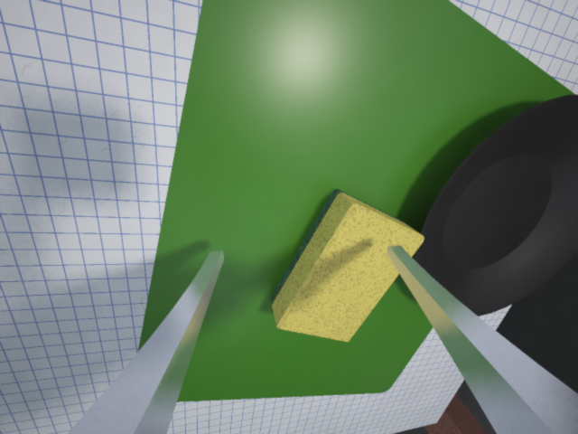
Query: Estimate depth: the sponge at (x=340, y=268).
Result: ~152 millimetres
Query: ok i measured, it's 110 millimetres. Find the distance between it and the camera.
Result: 110 millimetres
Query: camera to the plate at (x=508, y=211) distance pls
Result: ~146 millimetres
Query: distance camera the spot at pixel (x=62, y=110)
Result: ~81 millimetres
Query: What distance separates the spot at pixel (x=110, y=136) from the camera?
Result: ~87 millimetres
